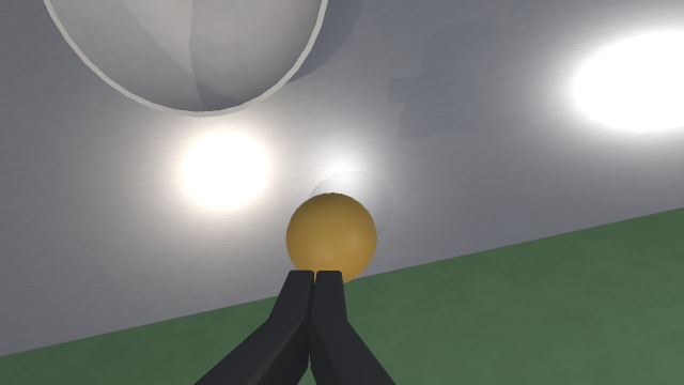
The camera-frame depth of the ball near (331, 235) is 209mm.
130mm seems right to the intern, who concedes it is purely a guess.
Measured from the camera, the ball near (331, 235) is 209mm away.
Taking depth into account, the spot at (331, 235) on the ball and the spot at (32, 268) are 276mm apart.
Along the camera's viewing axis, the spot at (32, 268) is 284mm out.
